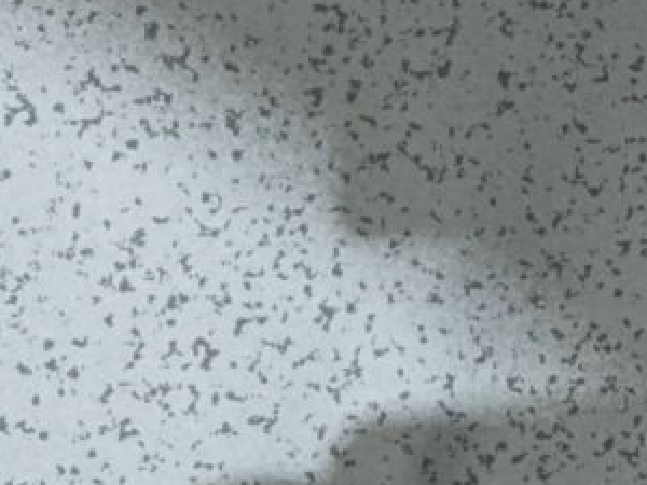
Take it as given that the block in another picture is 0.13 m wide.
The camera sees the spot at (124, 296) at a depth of 0.123 m.
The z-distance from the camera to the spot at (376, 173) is 0.129 m.
